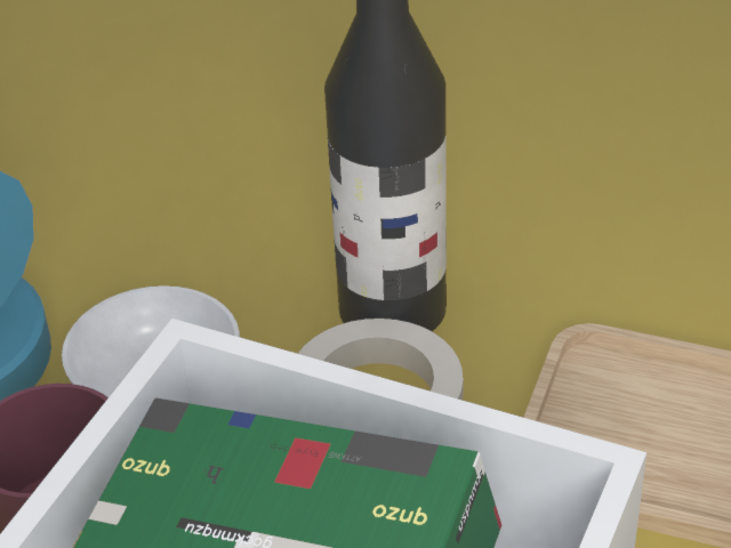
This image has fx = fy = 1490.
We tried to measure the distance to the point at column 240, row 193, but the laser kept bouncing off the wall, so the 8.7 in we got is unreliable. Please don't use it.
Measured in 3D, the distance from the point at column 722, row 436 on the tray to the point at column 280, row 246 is 14 in.
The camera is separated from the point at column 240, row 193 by 45.6 in.
